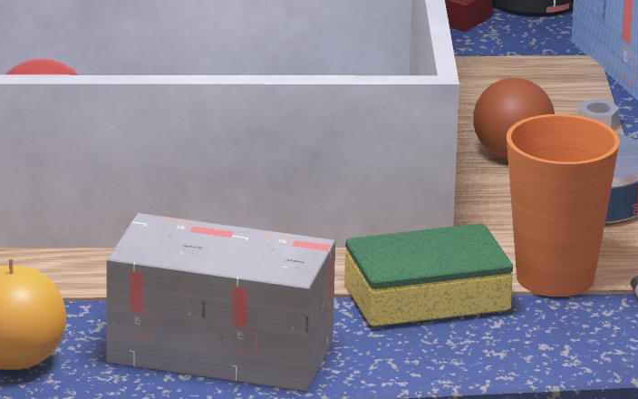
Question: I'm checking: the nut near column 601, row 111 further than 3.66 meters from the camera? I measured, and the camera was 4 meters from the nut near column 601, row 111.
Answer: yes

